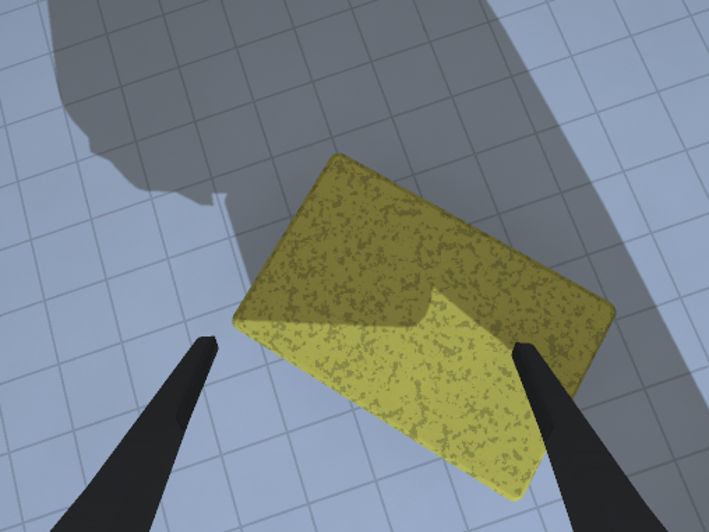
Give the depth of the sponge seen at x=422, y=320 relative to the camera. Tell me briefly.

The depth is 11.8 cm.

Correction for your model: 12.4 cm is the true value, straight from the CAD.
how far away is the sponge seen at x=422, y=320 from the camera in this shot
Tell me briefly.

You said it's 12.4 cm.

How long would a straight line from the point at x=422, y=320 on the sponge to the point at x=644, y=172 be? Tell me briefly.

I get 12.3 cm.

